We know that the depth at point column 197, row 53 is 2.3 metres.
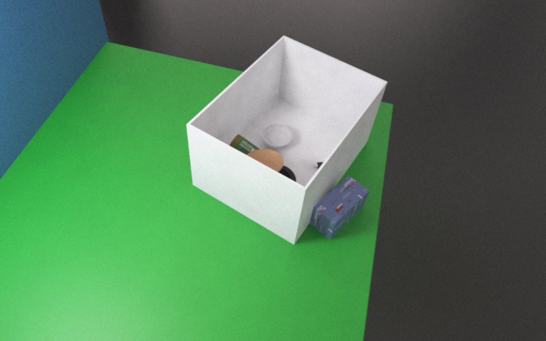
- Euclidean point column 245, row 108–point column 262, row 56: 0.129 metres
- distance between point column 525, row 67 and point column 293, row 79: 1.754 metres
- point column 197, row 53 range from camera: 2.3 metres
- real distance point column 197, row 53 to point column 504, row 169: 1.479 metres
